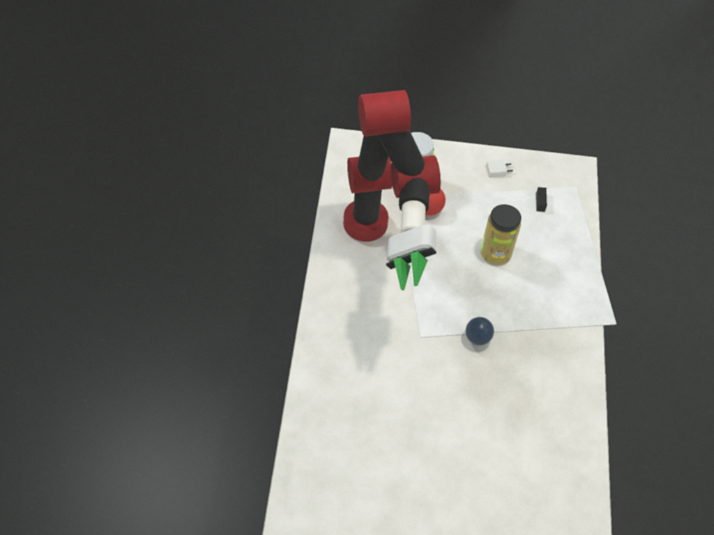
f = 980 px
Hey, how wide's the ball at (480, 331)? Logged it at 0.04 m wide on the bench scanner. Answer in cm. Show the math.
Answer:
Physical size ~ 4.0 cm (your figure)
So the width is 4.0 cm.
